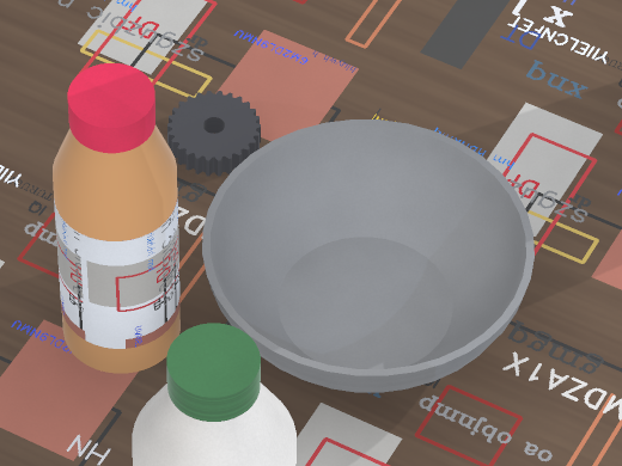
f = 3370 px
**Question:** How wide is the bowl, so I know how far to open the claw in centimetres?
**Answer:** 12.1 cm

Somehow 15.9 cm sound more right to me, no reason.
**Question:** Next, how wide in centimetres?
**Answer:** 12.1 cm

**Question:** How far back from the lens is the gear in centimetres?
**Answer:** 131.1 cm

